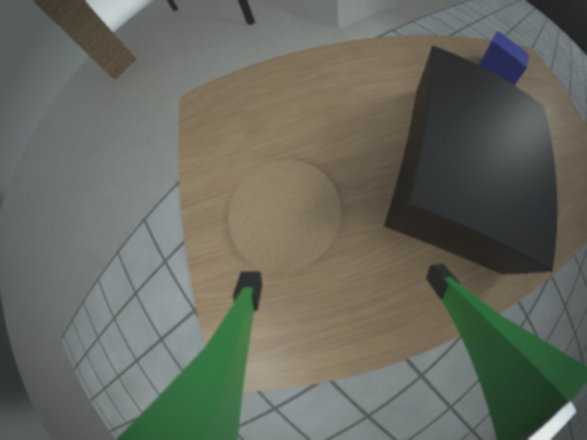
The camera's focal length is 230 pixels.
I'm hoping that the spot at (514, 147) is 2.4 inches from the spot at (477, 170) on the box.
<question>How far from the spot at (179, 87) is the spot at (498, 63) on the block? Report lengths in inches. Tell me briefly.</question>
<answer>57.4 inches</answer>
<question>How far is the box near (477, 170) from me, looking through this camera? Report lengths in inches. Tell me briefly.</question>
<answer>4.1 inches from the camera.</answer>
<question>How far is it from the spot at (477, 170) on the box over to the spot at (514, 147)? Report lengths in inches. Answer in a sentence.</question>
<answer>I'd say 1.9 inches.</answer>
